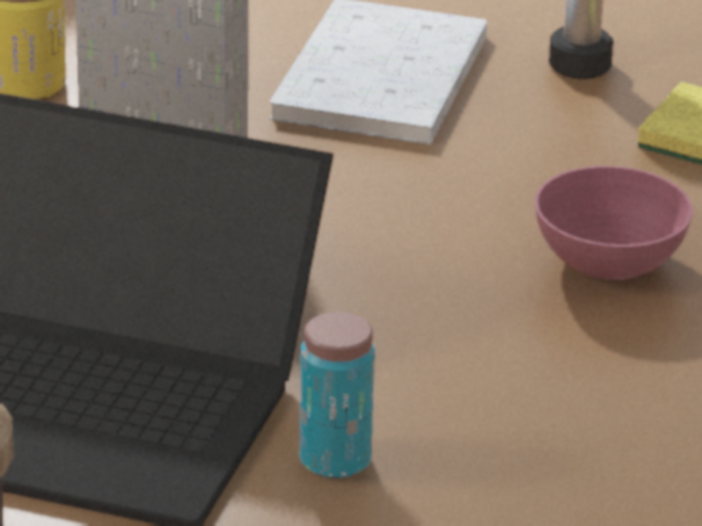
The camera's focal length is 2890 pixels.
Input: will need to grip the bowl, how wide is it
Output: 0.15 meters
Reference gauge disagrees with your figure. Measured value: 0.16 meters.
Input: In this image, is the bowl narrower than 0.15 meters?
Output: no
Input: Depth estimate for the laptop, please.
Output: 2.7 meters
